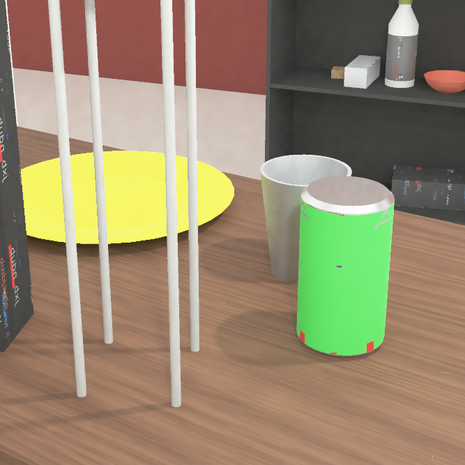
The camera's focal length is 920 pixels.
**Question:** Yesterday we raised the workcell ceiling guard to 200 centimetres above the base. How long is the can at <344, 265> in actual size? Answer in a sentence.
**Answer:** My estimate is 13.3 centimetres.

